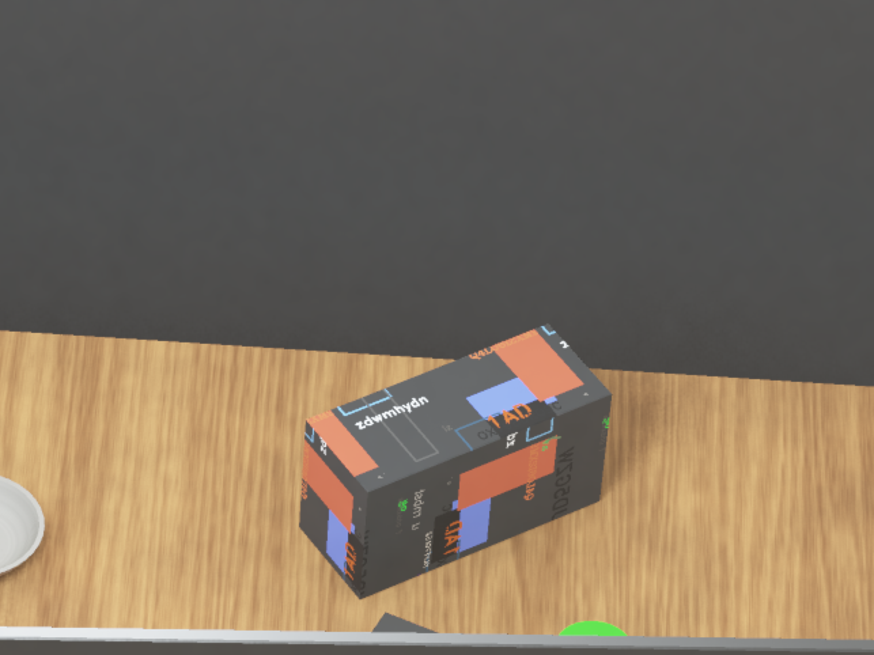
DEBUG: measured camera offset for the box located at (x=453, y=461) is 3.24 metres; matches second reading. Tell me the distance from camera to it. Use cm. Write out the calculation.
Depth ≈ 324.0 cm (from the question)
No estimate is needed, so the answer is 324.0 cm.
